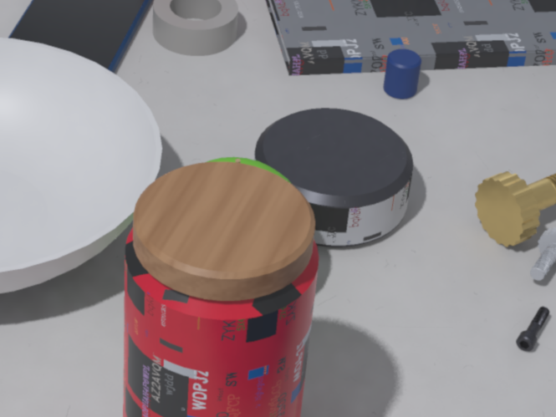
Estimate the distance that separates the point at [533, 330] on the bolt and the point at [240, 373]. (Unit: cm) ~21.4 cm.
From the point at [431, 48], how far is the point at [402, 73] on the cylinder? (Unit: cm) ~4.7 cm.
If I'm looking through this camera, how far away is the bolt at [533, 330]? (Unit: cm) ~76.6 cm.
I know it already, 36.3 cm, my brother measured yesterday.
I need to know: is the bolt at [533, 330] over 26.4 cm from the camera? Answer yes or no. Yes.
